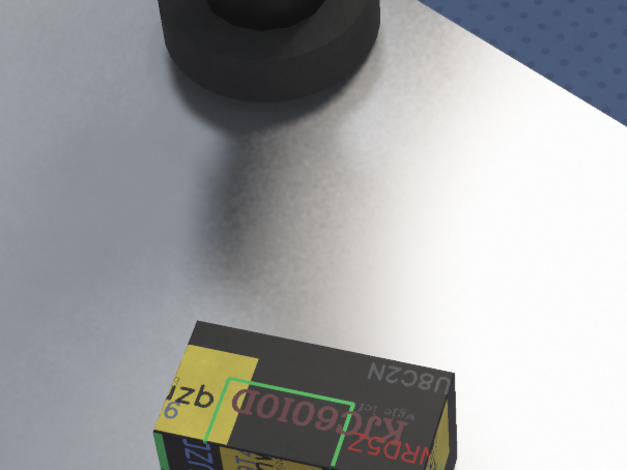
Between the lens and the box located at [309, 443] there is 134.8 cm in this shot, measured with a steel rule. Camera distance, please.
134.8 cm
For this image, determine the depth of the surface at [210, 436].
~135.6 cm
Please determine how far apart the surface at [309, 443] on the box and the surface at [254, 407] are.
~4.2 cm
